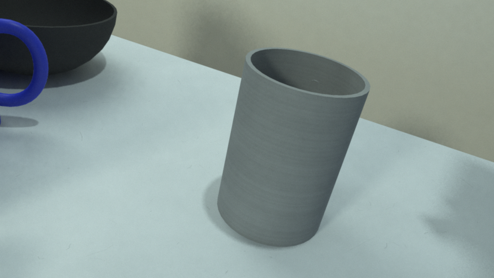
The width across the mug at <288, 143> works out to 2.8 inches.
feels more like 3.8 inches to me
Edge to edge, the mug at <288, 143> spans 2.8 inches.
